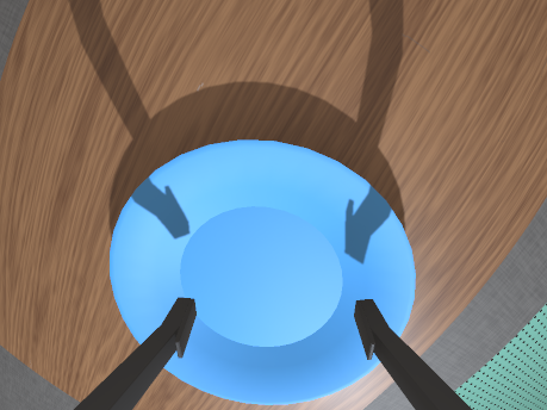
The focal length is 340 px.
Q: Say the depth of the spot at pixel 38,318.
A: approx. 21 centimetres
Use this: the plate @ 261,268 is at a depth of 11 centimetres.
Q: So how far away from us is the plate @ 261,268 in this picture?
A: 11 centimetres
